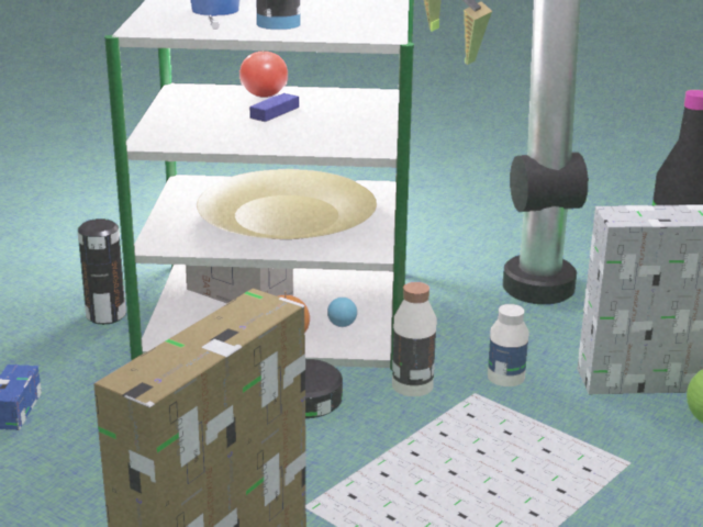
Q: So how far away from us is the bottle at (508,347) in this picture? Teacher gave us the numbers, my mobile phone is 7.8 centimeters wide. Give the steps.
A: True size: about 4.3 cm
Edge pixels: (490, 343), (526, 346)
Size in pixels = sqrt((526 - 490)^2 + (346 - 343)^2) = 36 px
Focal length: about 1150 px
Depth = focal length * true size / size in pixels = 1150 * 4.3 / 36 = 137.4 cm
